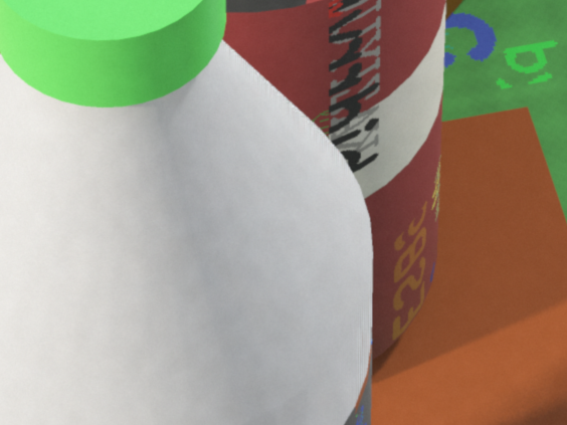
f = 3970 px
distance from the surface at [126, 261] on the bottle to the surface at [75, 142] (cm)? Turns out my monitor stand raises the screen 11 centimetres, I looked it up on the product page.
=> Approximately 1.8 cm.
